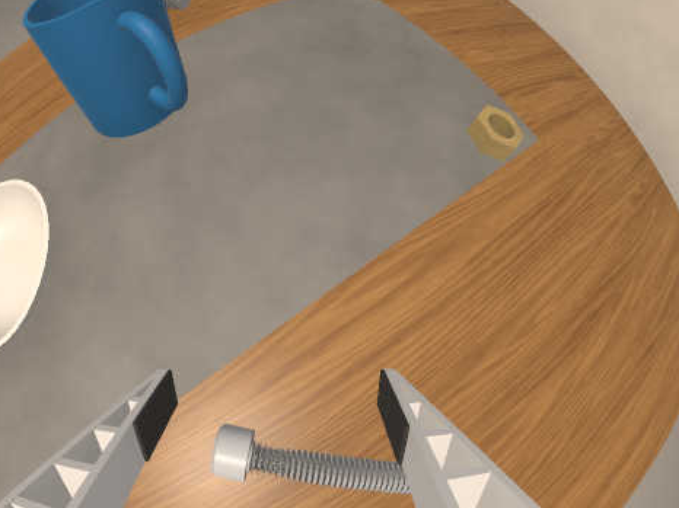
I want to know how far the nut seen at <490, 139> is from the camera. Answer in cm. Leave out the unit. 20
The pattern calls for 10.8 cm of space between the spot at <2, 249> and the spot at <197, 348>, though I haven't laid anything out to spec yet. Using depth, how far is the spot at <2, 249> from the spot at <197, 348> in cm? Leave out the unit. 15.4
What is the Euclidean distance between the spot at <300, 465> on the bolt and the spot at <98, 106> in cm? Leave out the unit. 21.6
